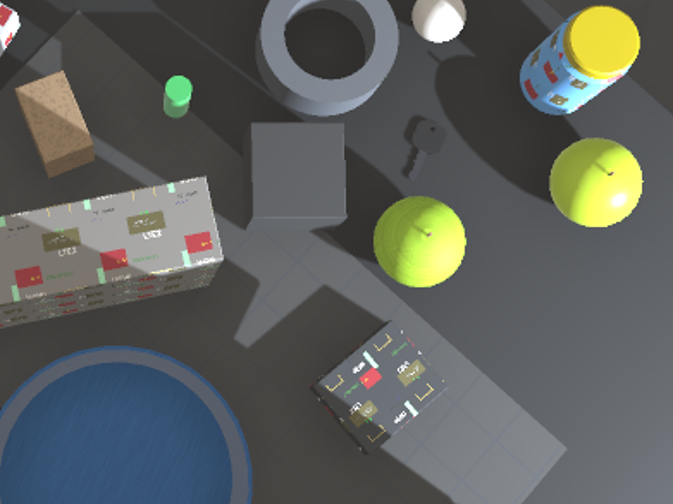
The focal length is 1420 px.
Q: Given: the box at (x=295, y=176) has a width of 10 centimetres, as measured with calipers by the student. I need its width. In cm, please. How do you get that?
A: Physical span = 10.0 cm (your figure)
There's nothing to calculate: the width is 10.0 cm.
